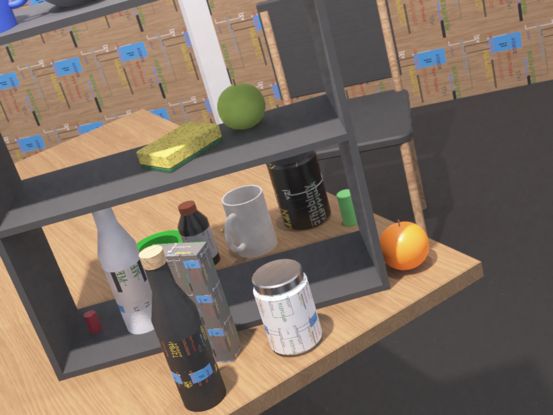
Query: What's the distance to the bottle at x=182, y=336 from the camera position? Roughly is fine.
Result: 103 cm
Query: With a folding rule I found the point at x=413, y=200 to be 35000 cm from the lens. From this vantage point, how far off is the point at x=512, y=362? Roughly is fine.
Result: 213 cm
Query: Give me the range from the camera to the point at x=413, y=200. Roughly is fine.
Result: It looks closer to 254 cm, so I'd double-check that 35000 cm.
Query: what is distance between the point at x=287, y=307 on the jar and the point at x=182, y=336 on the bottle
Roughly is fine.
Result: 15 cm
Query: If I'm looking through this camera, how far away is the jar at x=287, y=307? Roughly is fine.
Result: 110 cm
